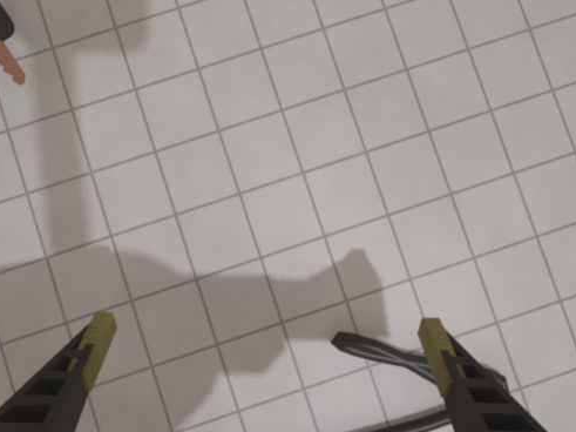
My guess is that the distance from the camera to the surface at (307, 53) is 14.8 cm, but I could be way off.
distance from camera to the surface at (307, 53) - 19.5 cm.
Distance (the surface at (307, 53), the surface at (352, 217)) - 8.1 cm.
